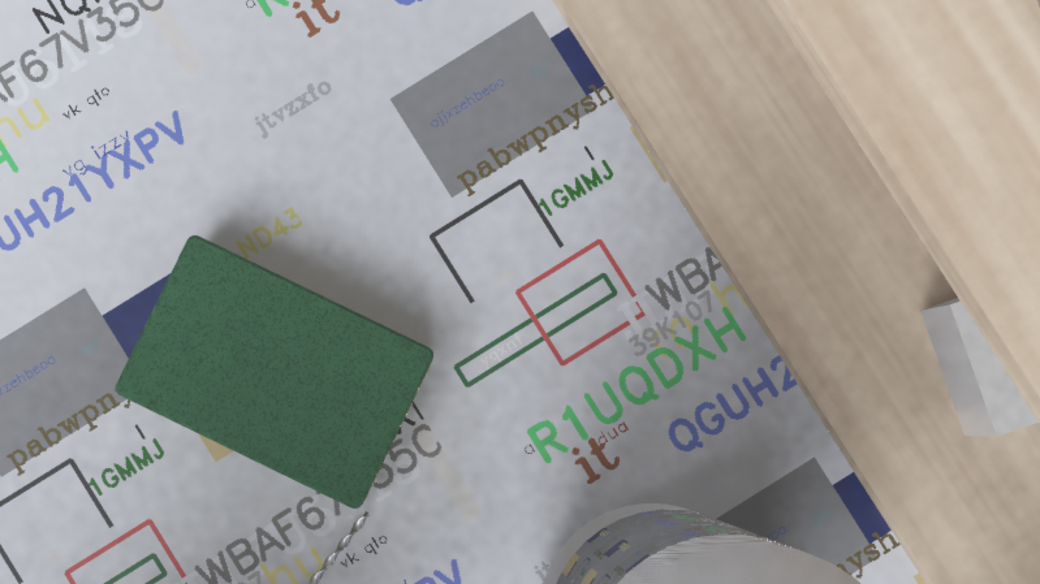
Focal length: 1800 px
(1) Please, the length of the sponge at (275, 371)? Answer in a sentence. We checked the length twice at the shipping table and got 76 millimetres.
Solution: The true length of the sponge at (275, 371), not its pixel size, is 76 millimetres.
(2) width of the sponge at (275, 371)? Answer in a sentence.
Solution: For the sponge at (275, 371), the width is 50 millimetres.
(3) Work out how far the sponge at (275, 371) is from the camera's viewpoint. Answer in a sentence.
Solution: In camera coordinates, the sponge at (275, 371) has a depth of 501 millimetres.
